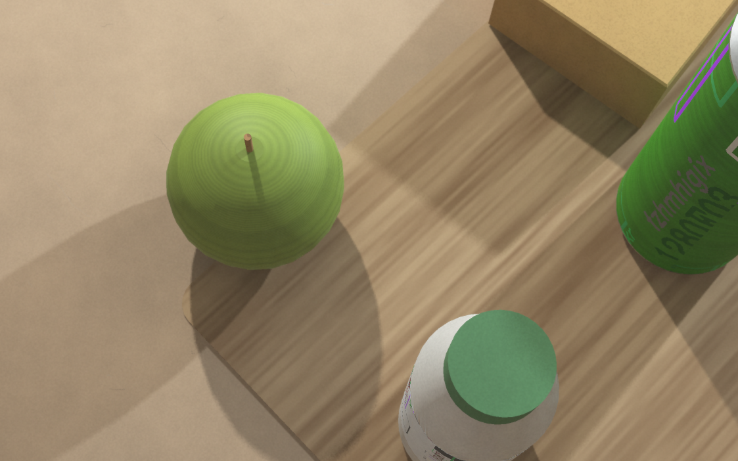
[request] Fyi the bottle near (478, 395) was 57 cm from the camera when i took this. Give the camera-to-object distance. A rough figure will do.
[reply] 57 cm
